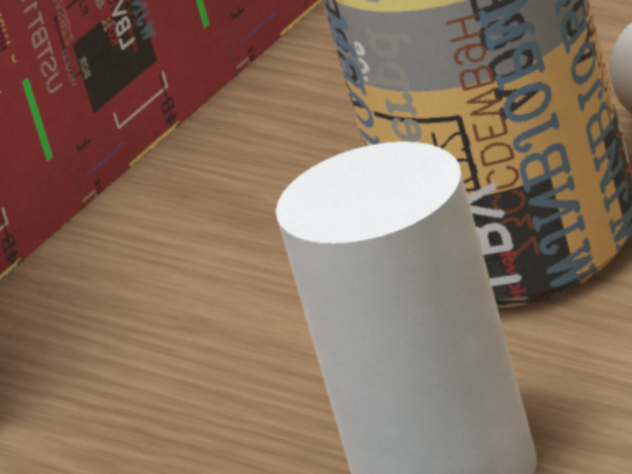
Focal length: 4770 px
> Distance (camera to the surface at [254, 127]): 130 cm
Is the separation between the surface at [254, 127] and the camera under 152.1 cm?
Yes
